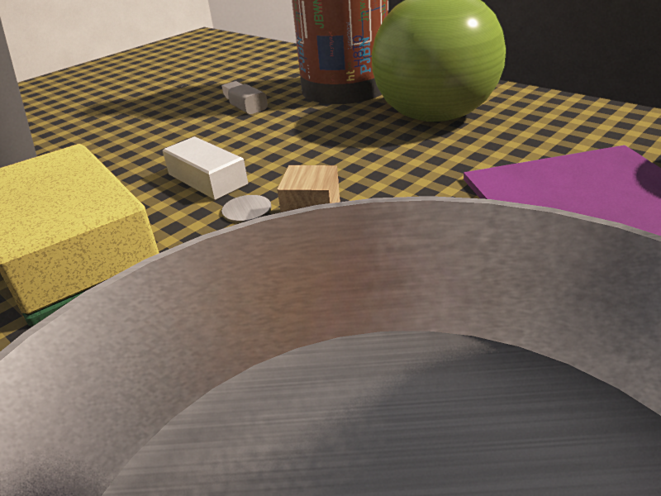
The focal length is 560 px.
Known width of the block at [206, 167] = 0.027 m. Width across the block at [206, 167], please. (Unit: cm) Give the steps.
True span ≈ 2.7 cm (as stated)
Answer: 2.7 cm
